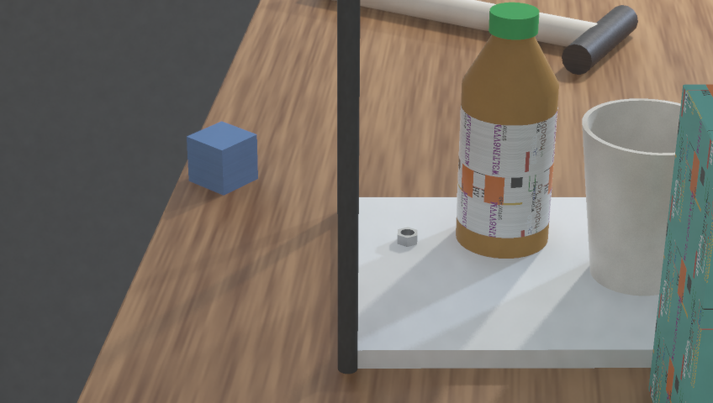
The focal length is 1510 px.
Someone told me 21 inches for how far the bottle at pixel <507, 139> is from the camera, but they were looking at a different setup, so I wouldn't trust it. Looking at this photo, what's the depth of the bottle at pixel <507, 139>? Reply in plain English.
Close to 36.2 inches.

